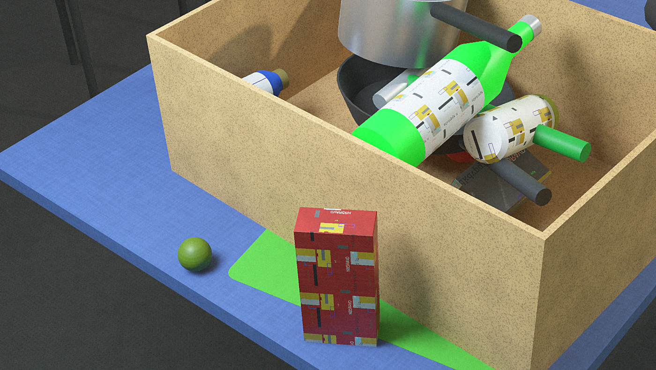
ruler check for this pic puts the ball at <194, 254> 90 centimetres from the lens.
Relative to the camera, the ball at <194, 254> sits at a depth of 90 centimetres.
